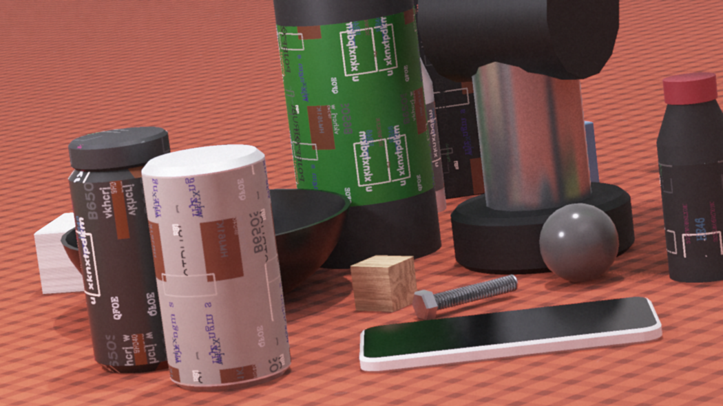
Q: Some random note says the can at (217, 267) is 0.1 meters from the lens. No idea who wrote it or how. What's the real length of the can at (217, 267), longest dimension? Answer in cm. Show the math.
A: Distance from the camera ≈ 139.4 cm
Endpoints: (201, 147), (232, 389)
Size in the image = √((232 − 201)² + (389 − 147)²) = 244 px
Focal length ≈ 2620 px
Physical size = distance from the camera × size in the image / focal length = 139.4 × 244 / 2620 = 13.0 cm
